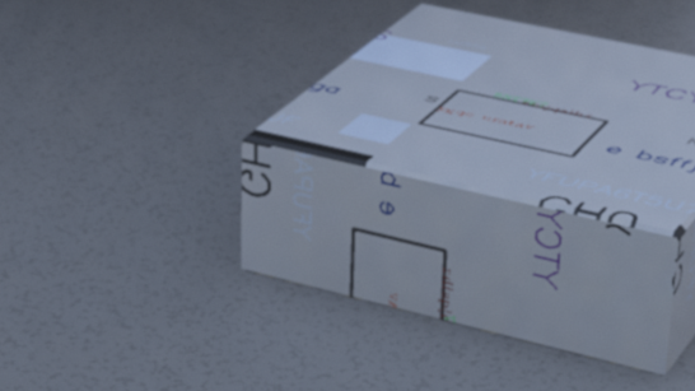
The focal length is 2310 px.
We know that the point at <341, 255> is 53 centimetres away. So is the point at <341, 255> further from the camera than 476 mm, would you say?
Yes
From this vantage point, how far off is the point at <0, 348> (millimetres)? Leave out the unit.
508
